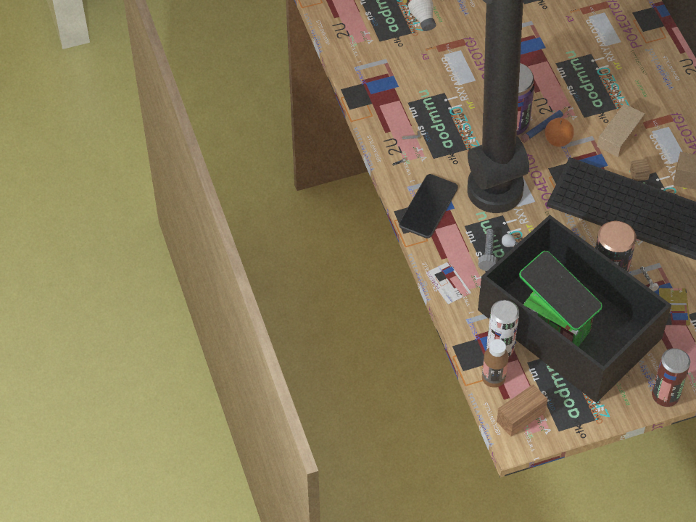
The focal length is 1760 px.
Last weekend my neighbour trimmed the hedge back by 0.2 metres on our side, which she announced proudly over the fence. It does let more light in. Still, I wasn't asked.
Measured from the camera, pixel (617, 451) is 4.1 metres away.
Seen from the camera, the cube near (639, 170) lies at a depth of 3.6 metres.
